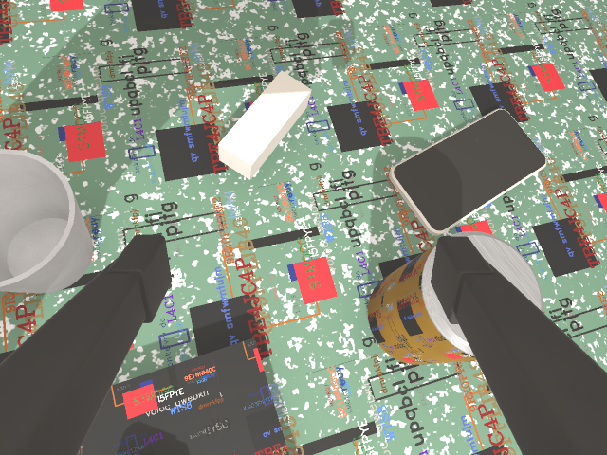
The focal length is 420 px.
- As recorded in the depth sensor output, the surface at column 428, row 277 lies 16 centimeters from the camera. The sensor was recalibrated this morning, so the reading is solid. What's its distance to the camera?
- 16 centimeters
